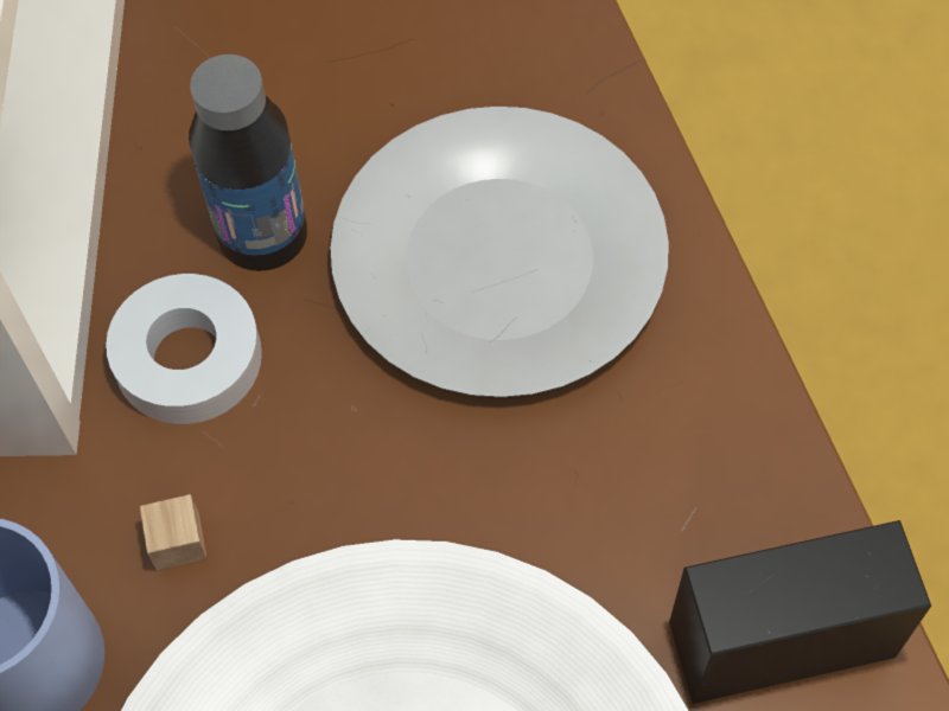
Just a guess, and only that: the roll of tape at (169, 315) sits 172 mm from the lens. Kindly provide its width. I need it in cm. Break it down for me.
Depth ≈ 75.6 cm
Endpoints: (113, 372), (255, 325)
Size in the image = √((255 - 113)² + (372 - 325)²) = 150 px
Focal length ≈ 1670 px
Real size = depth · size in the image / focal length = 75.6 · 150 / 1670 = 6.8 cm
